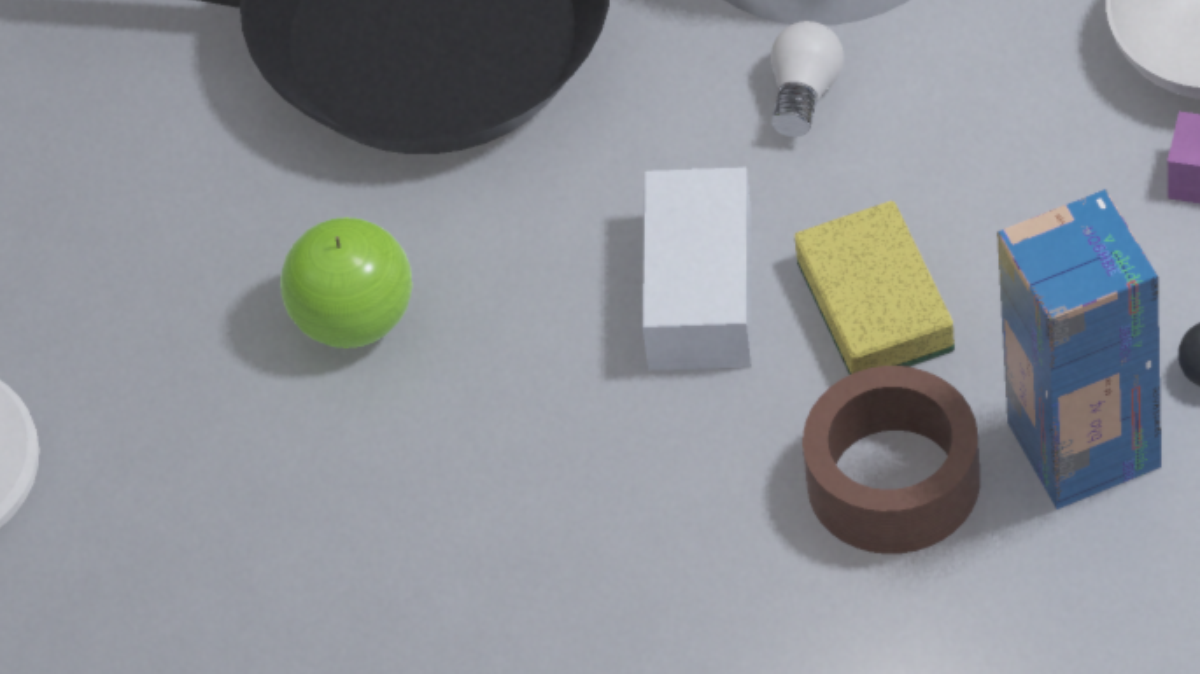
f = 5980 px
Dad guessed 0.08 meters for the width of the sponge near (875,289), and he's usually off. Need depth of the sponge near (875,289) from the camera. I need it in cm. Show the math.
True span ≈ 7.2 cm
Edge pixels: (822, 316), (925, 268)
Span in the image = sqrt((925 - 822)^2 + (316 - 268)^2) = 114 px
Depth = focal length * true span / span in the image = 5980 * 7.2 / 114 = 377.7 cm
